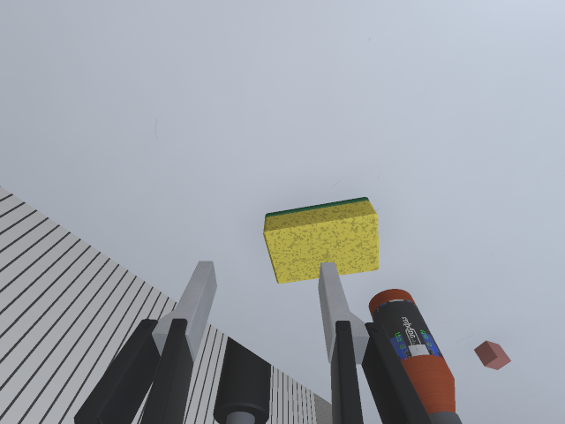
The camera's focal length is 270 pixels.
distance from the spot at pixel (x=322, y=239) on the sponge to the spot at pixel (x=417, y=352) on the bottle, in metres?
The distance is about 0.135 meters.
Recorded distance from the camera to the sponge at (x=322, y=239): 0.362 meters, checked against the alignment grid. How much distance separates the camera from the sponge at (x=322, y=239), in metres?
0.362 meters from the camera.
